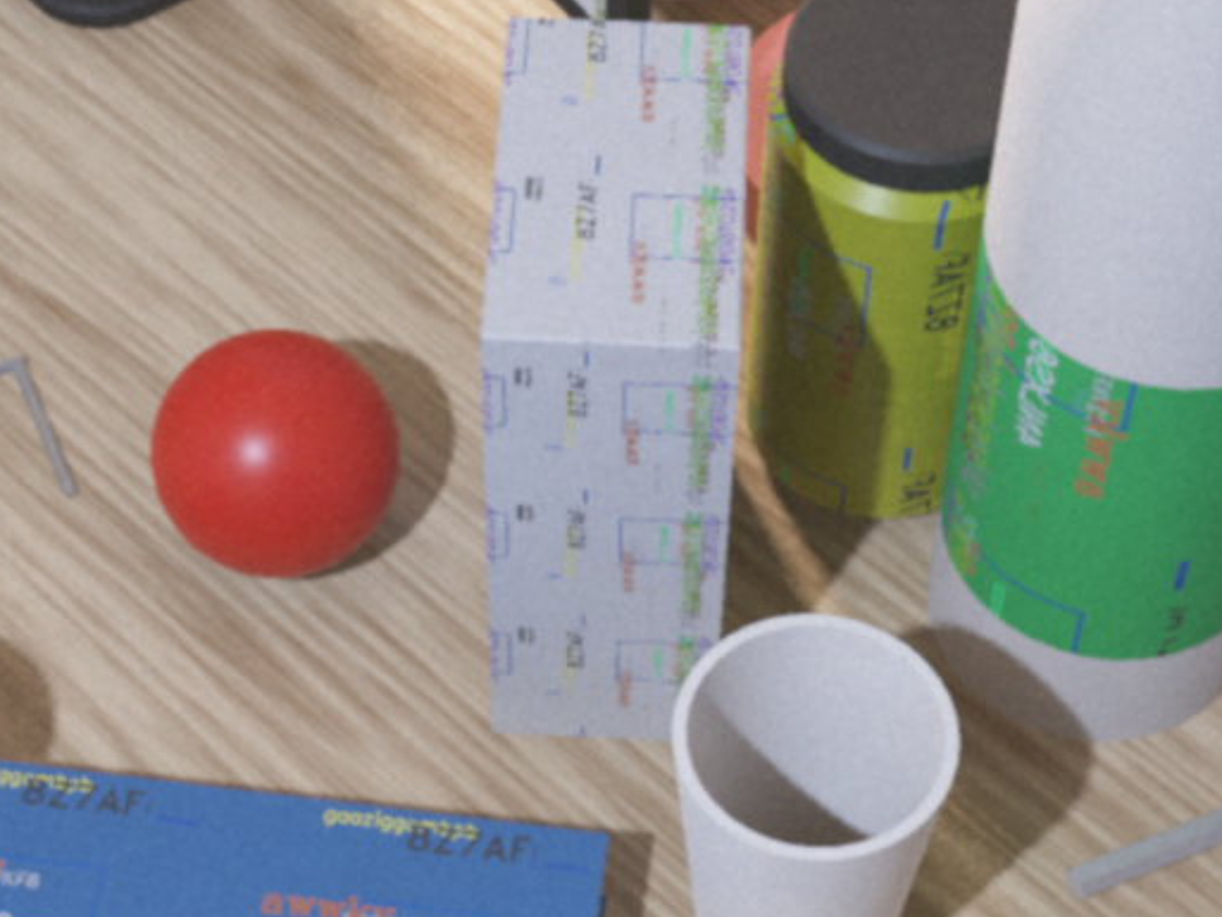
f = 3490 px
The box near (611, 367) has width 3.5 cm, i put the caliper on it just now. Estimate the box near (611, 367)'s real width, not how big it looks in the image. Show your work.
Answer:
Physical size ≈ 3.5 cm (your figure)
No estimate is needed, so the answer is 3.5 cm.
